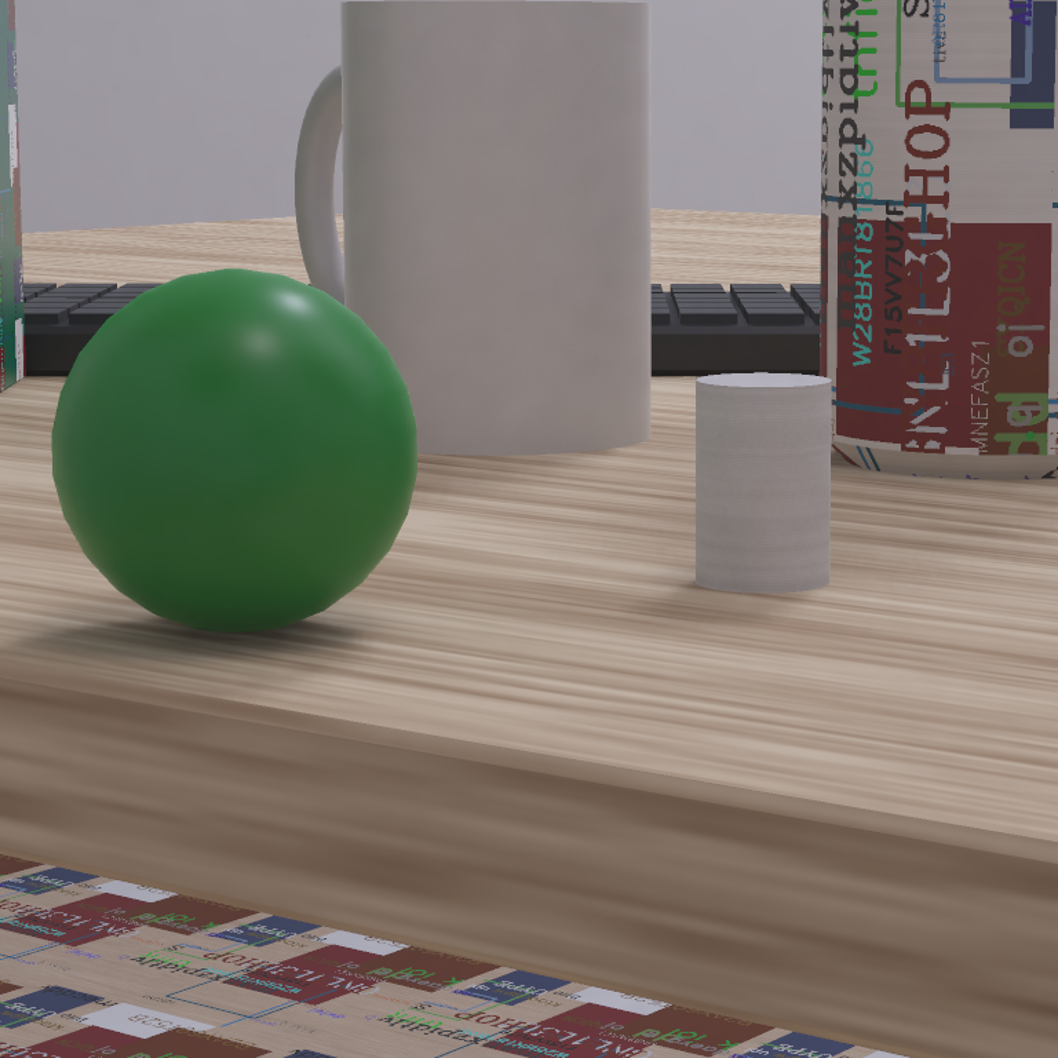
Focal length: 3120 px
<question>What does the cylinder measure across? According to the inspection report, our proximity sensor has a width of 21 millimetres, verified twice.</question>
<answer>Probably around 23 millimetres.</answer>
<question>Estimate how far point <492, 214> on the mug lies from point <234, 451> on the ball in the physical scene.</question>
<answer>It's about 242 millimetres.</answer>
